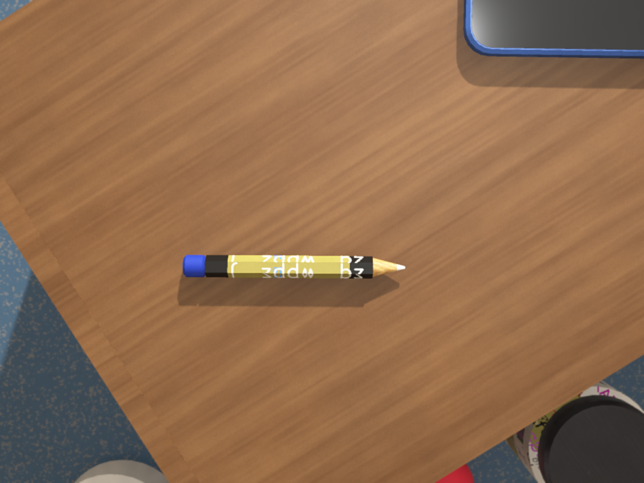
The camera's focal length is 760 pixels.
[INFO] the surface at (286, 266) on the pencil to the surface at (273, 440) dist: 0.072 meters
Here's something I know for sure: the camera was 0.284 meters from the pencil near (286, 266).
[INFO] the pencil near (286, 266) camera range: 0.284 meters
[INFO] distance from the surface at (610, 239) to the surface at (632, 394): 0.233 meters
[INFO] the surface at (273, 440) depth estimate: 0.295 meters
